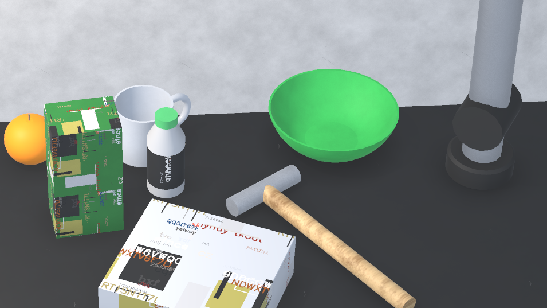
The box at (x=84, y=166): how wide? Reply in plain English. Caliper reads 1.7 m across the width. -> That 1.7 m doesn't fit this picture. I'd estimate 0.1 m.
